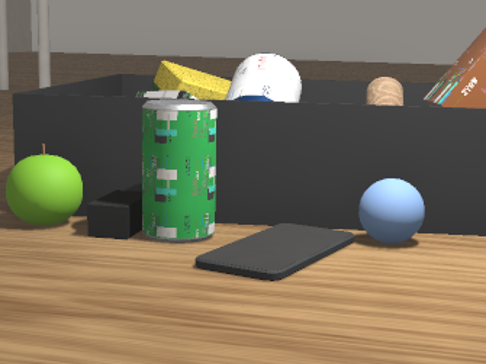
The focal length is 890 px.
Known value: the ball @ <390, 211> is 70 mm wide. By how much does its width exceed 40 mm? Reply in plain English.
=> Going by the figure you gave, it's 30 mm.
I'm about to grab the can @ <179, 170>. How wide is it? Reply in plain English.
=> 80 mm
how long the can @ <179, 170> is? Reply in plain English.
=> 156 mm.
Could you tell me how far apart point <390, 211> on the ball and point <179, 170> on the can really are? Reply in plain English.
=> 236 mm
